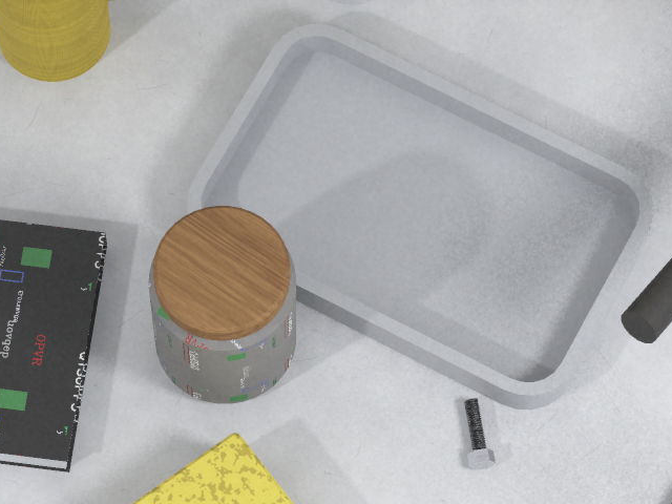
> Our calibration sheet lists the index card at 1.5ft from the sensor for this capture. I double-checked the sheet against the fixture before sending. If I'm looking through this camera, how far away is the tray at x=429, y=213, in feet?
5.8ft
